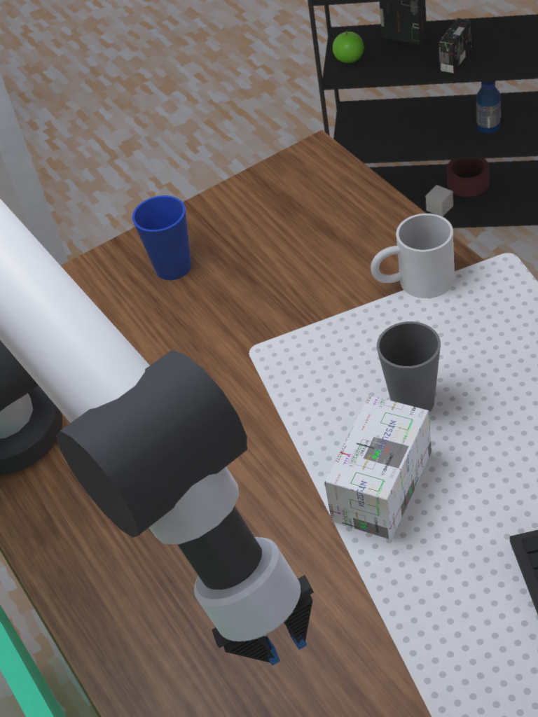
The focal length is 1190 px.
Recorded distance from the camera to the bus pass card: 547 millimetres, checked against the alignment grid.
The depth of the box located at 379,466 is 1206 millimetres.
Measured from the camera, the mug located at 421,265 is 1417 millimetres away.
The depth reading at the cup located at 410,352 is 1327 millimetres.
